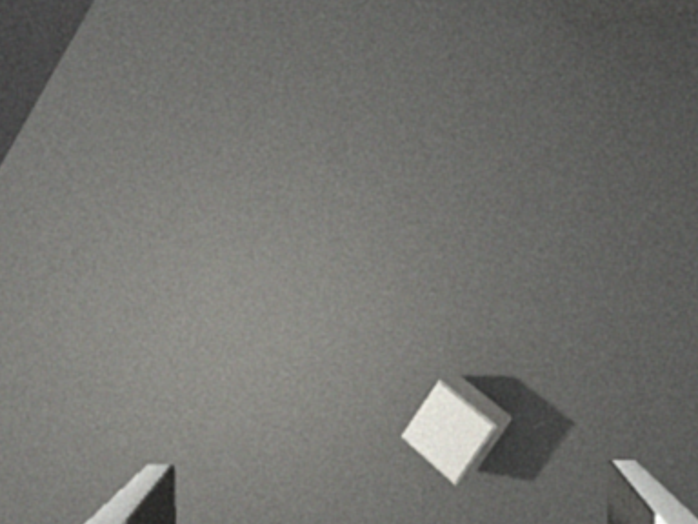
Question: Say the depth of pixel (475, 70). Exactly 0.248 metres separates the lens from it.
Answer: 0.248 metres

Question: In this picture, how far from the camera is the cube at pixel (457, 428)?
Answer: 0.21 metres

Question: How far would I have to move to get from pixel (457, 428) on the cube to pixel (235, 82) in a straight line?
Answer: 0.202 metres

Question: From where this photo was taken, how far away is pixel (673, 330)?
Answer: 0.203 metres

